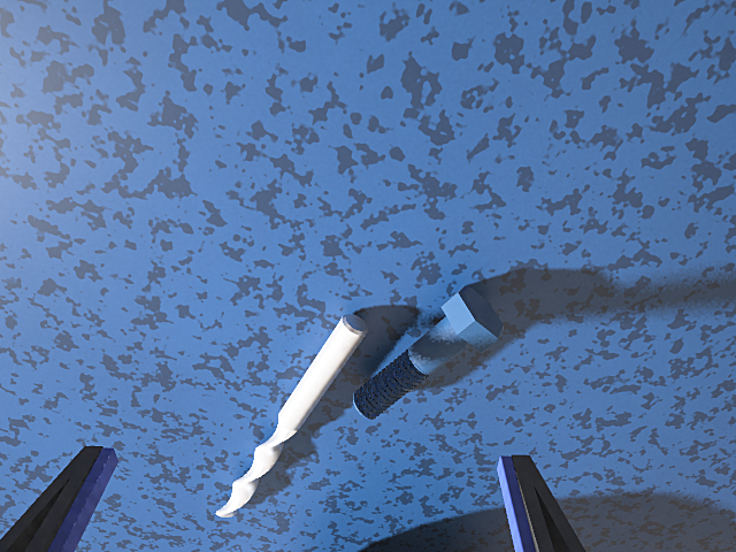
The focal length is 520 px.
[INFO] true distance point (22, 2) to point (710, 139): 0.12 metres
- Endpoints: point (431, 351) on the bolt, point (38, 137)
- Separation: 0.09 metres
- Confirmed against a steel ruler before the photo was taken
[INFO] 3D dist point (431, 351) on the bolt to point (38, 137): 0.09 metres
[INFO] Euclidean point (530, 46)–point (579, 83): 0.01 metres
